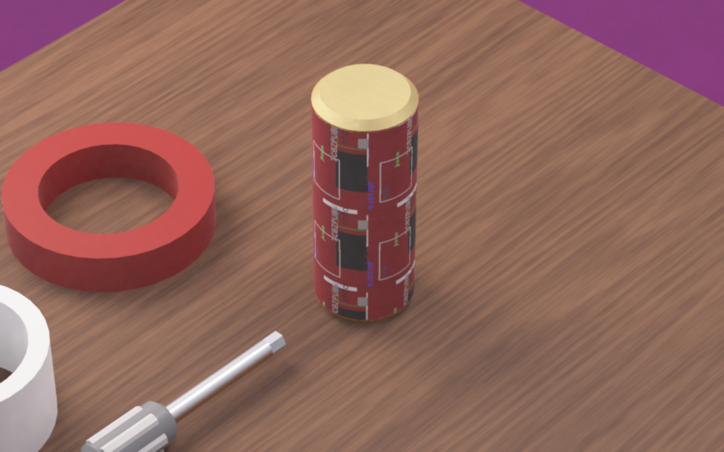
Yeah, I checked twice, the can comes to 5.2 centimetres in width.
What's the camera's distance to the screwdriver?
112.9 centimetres

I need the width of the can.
5.2 centimetres

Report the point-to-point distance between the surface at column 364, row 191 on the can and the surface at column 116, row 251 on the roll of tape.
14.9 centimetres

